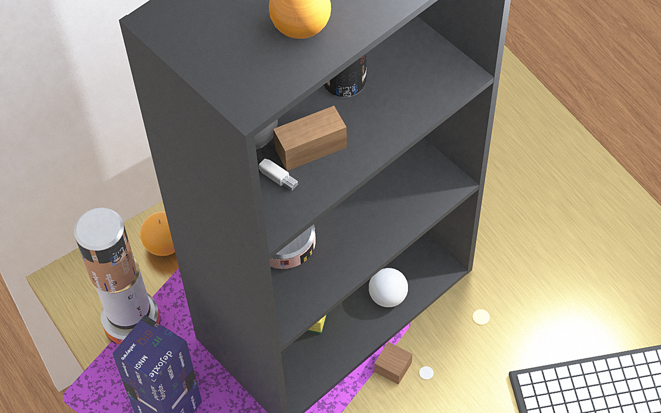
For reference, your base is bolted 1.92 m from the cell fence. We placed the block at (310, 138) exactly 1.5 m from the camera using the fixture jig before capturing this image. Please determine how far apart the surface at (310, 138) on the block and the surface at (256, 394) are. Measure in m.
The direct distance between the surface at (310, 138) on the block and the surface at (256, 394) works out to 0.52 m.
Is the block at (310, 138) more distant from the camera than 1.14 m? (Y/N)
Y
